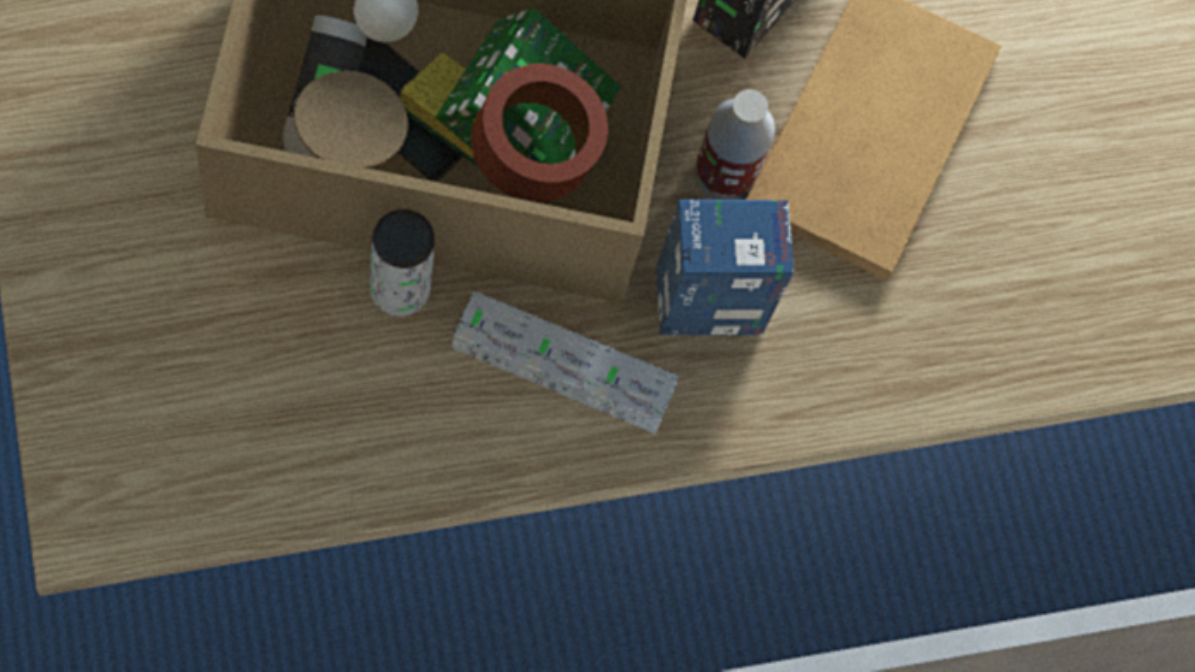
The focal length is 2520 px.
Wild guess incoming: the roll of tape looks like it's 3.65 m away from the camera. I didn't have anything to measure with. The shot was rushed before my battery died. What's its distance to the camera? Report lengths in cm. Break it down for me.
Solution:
Real span ~ 10.7 cm
Edges: (482, 104), (596, 161)
Span in the image = sqrt((596 - 482)**2 + (161 - 104)**2) = 127 px
Depth = focal length * real span / span in the image = 2520 * 10.7 / 127 = 212.3 cm
